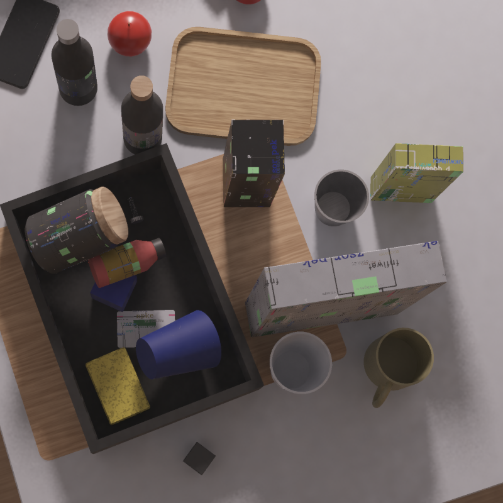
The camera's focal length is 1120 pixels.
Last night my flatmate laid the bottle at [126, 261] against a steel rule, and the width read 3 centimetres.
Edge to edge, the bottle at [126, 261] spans 3 centimetres.
